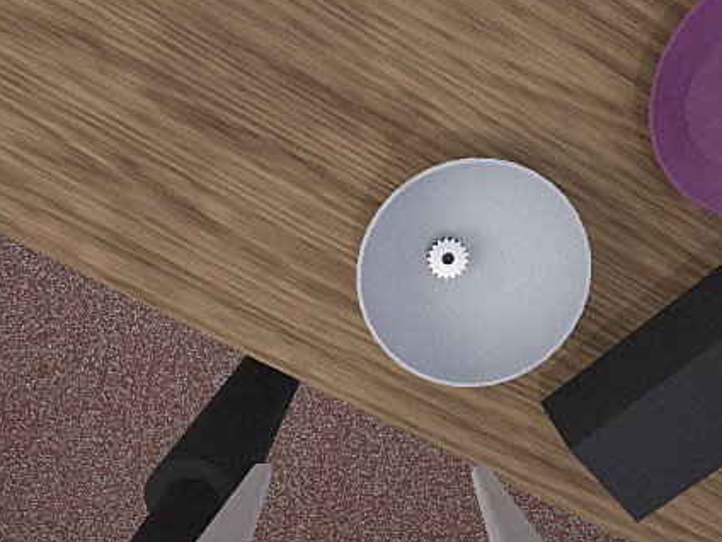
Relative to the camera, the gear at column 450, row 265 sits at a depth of 381 mm.
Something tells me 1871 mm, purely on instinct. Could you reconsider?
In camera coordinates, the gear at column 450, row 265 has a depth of 381 mm.
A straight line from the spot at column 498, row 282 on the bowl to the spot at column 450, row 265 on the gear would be 46 mm long.
